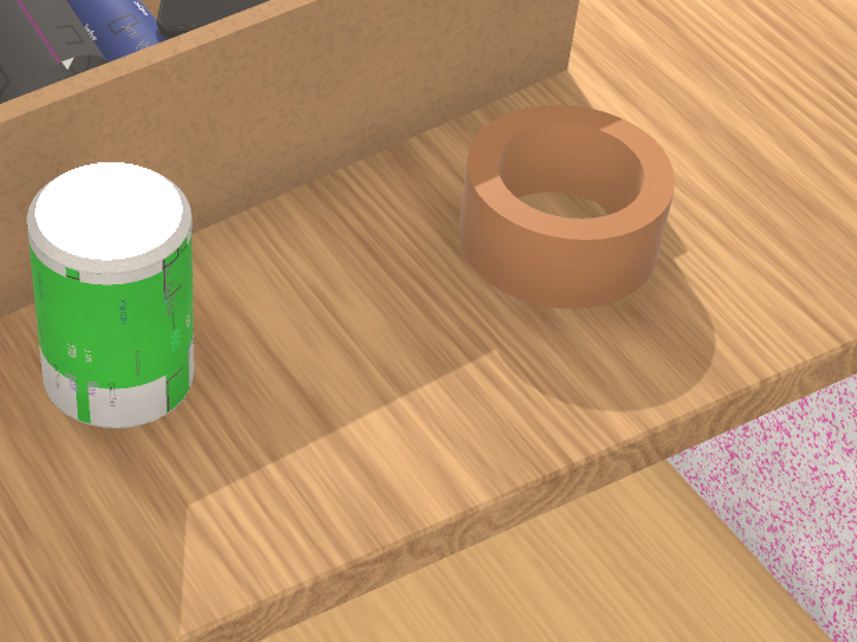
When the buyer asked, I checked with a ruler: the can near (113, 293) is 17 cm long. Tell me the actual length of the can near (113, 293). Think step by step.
Real span = 17.0 cm, as given
Answer: 17.0 cm
